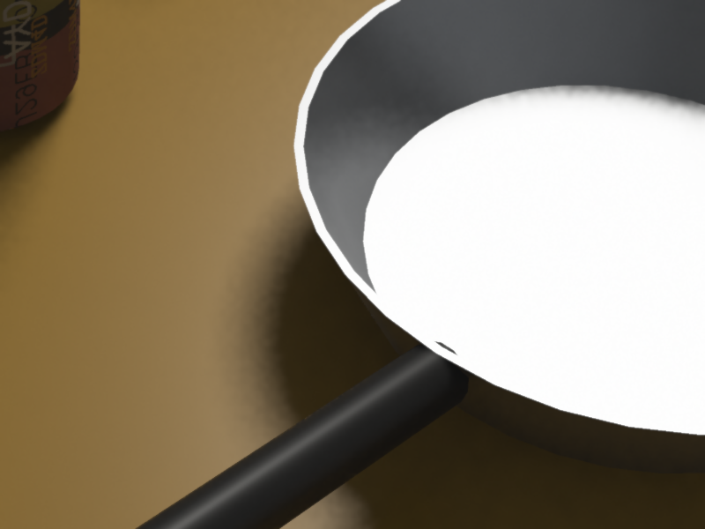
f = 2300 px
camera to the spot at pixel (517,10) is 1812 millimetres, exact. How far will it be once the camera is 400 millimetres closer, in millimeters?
It works out to 1412 millimetres.
